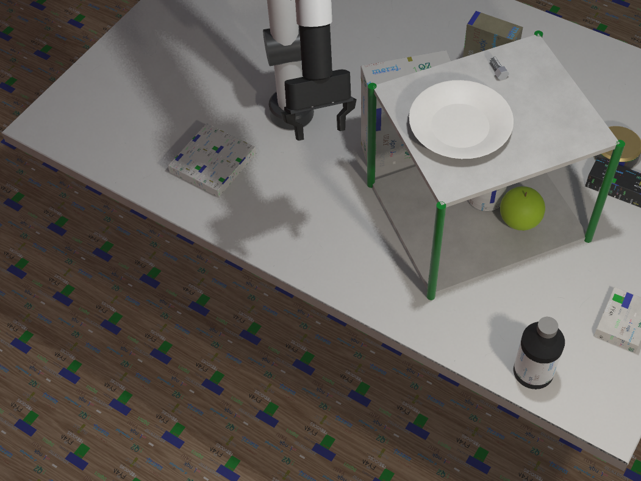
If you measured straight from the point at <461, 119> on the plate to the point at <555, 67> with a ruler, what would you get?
Around 0.2 m, point to point.
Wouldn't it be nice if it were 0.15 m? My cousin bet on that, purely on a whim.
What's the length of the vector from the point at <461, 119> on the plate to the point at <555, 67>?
It's about 0.2 m.
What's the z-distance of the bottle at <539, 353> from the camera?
1.47 m, roughly.
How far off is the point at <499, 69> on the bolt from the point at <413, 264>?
~0.36 m
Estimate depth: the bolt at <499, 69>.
1.57 m from the camera.
